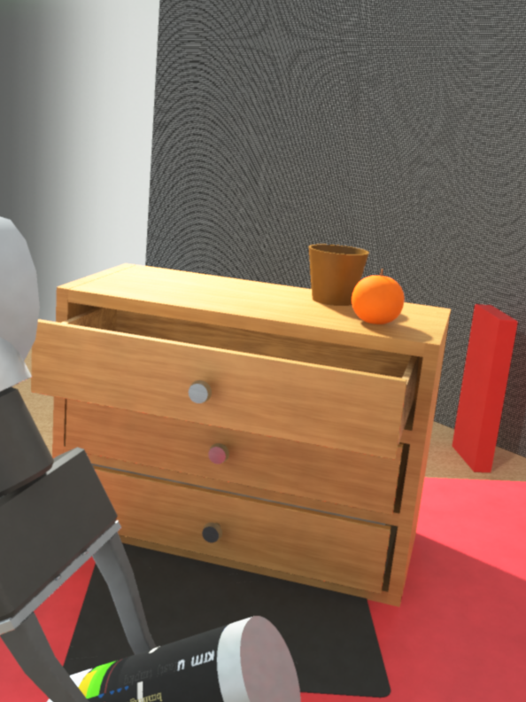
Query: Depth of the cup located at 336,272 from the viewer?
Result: approximately 1.202 meters
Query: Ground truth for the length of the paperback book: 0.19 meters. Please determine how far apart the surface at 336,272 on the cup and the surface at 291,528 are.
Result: approximately 0.357 meters
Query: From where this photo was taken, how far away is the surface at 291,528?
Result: approximately 1.153 meters
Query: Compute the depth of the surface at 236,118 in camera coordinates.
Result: approximately 5.5 meters
